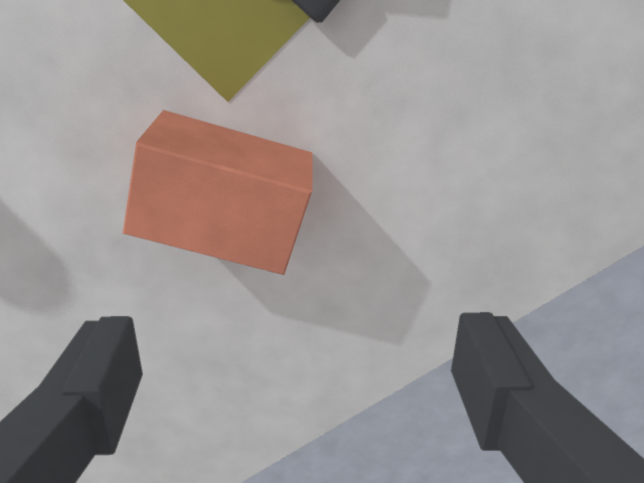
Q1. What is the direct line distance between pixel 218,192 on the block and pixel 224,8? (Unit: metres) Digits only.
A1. 0.1

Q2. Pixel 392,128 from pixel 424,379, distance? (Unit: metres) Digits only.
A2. 1.122

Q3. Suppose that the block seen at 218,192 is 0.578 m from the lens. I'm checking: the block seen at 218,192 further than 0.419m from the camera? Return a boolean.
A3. True

